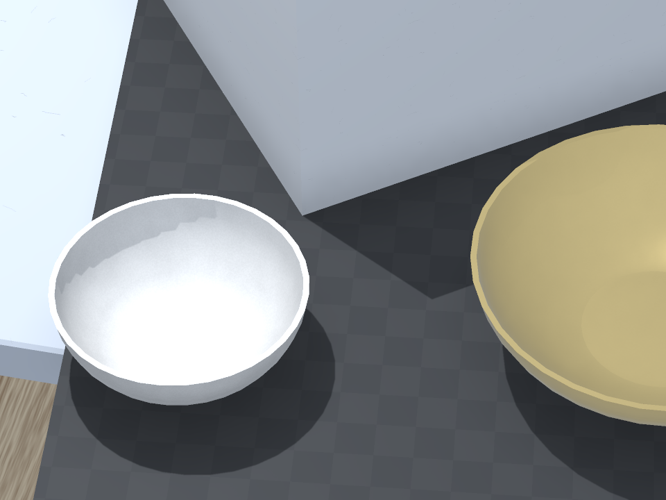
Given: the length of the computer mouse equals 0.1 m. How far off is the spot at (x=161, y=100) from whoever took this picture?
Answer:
1.43 m
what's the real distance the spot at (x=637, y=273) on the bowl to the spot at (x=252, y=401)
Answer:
0.21 m
